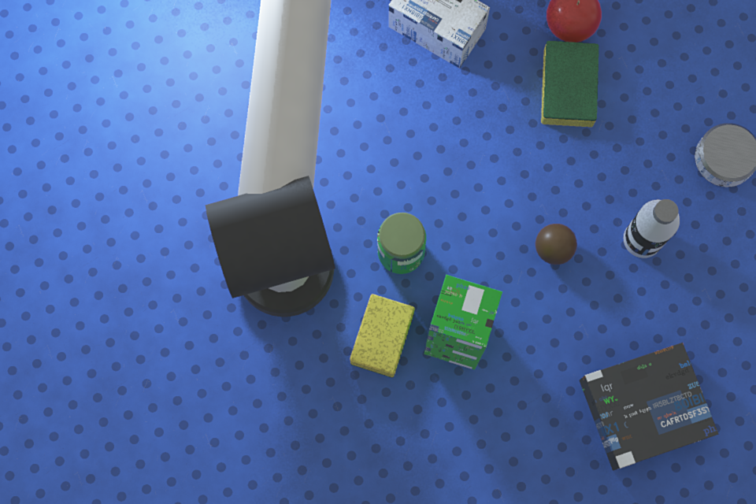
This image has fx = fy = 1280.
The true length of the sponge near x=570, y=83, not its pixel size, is 0.12 metres.
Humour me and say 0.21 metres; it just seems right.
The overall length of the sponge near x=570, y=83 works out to 0.12 metres.
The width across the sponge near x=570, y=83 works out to 0.08 metres.
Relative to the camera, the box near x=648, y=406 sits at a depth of 1.67 metres.
